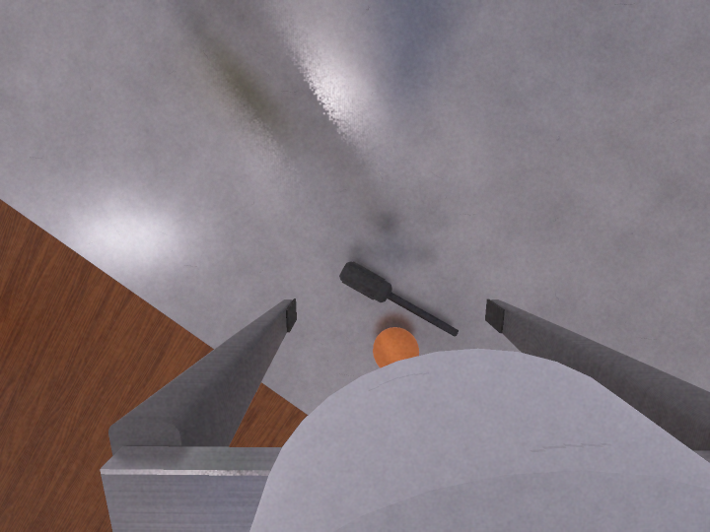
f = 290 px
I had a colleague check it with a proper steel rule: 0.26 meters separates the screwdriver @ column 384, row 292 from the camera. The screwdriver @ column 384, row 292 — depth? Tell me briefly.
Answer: Depth: 0.26 meters.
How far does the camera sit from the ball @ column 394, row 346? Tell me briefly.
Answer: Depth: 0.25 meters.
